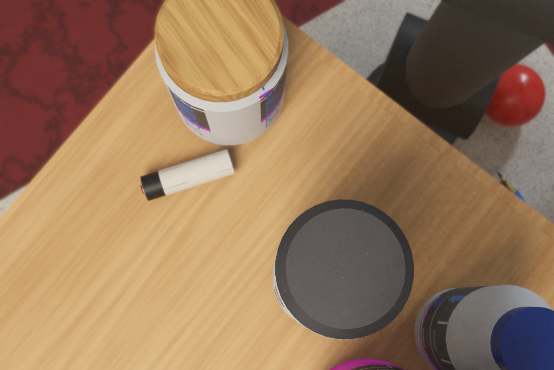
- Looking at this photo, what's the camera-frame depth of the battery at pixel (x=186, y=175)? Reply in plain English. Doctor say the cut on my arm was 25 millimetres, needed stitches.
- About 410 millimetres from the camera.
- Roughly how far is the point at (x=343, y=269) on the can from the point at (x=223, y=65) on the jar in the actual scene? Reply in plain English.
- Looks like 106 millimetres.
